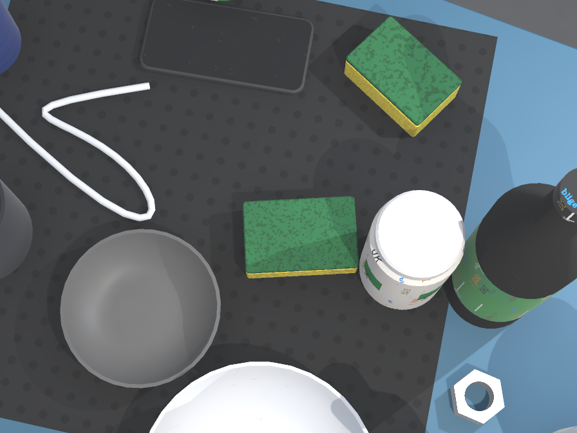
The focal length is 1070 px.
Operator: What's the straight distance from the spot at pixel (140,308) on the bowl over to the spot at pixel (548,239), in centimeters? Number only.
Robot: 37.3
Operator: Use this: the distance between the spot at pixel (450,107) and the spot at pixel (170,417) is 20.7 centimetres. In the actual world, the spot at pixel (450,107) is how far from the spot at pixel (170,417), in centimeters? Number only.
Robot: 20.7
